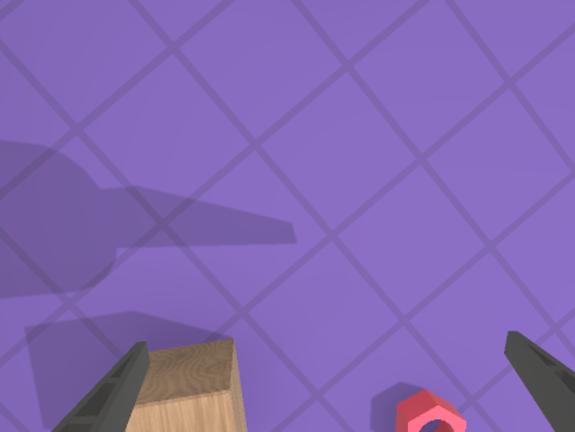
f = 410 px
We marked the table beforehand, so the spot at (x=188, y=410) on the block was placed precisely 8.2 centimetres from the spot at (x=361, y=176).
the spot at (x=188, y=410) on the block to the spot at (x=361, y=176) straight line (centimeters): 8.2
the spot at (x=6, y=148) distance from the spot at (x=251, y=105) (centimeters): 7.4
